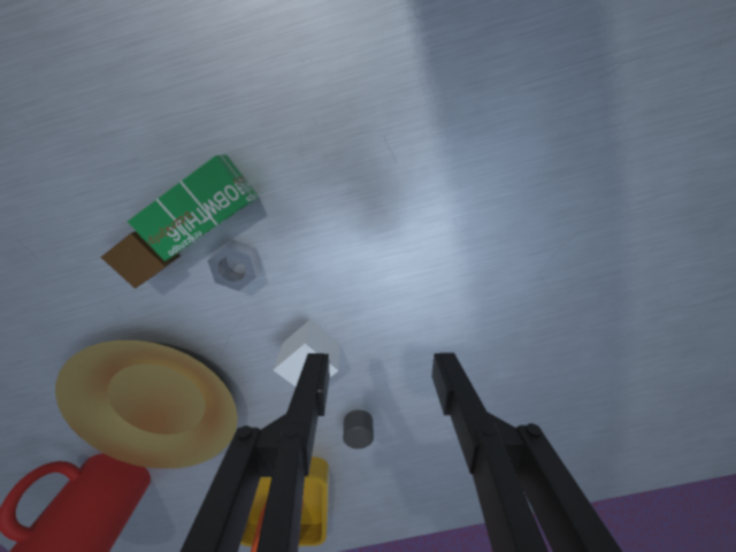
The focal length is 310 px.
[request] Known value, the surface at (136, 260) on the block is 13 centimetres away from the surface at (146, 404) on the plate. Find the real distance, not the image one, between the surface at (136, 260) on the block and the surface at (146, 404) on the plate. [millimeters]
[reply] 130 mm
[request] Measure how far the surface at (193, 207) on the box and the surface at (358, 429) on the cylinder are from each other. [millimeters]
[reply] 191 mm
